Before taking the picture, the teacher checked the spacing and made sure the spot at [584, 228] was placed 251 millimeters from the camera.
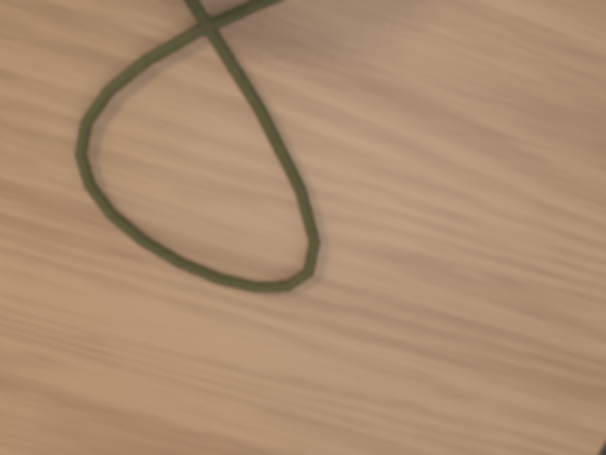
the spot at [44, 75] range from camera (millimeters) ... 217
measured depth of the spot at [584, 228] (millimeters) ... 251
